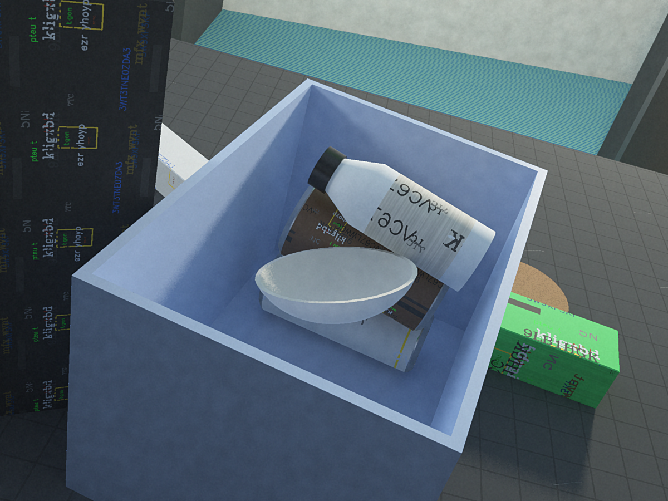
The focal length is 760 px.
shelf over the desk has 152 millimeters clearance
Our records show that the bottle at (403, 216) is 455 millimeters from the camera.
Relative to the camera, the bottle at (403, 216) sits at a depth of 455 millimeters.
